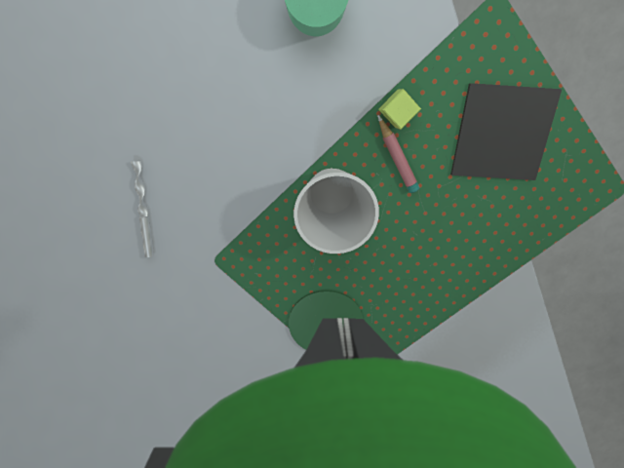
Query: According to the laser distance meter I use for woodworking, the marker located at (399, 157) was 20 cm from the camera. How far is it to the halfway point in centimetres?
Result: 10 centimetres
